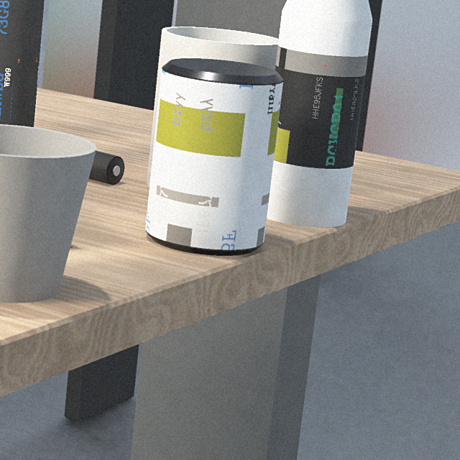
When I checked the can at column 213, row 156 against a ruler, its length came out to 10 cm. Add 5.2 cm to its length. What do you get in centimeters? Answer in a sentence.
That comes to 15.2 cm.
